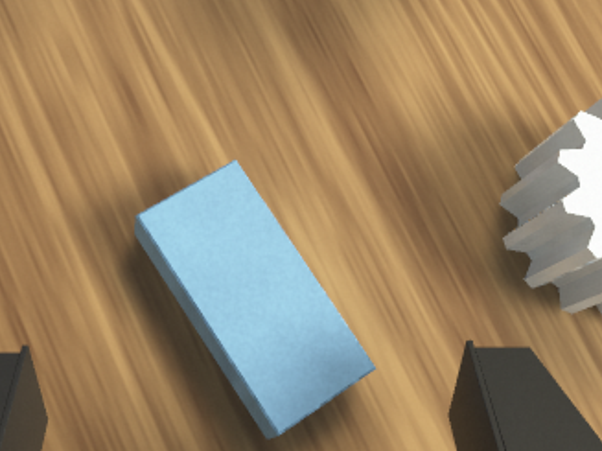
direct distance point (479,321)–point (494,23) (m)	0.062
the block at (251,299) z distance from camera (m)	0.13
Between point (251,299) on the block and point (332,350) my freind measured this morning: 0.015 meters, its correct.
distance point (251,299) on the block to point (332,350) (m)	0.015
